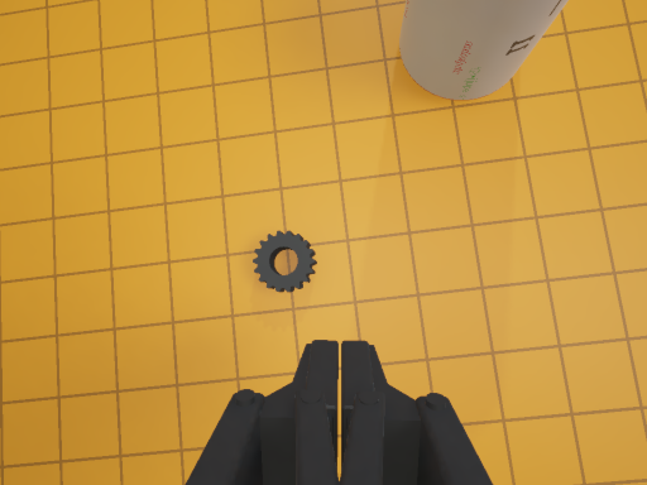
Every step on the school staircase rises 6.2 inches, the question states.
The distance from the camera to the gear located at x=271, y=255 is 8.3 inches.
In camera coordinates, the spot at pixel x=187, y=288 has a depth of 8.8 inches.
